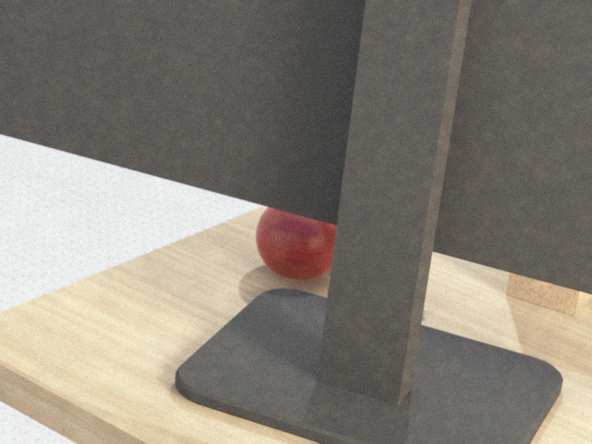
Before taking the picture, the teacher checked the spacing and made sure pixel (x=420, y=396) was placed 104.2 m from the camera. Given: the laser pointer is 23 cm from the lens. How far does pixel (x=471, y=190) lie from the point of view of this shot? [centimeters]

Somewhere near 98.9 cm.

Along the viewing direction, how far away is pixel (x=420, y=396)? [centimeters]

104.2 m can't be right. It looks like about 104.2 cm.

